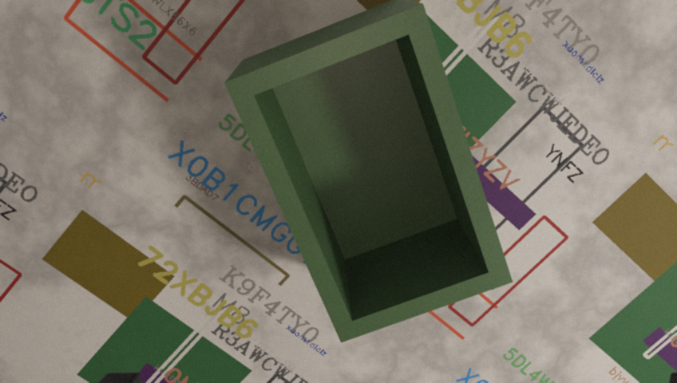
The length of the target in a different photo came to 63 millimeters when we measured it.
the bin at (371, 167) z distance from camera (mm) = 262
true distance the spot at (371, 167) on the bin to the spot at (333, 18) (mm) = 63
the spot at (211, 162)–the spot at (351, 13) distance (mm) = 84
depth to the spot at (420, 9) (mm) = 191
